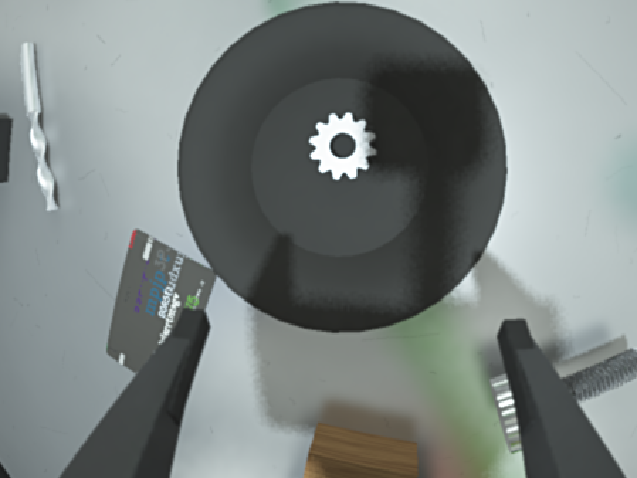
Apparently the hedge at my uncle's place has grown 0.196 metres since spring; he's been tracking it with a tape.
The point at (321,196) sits 0.175 metres from the camera.
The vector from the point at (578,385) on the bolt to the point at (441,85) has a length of 0.146 metres.
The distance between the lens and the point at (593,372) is 0.149 metres.
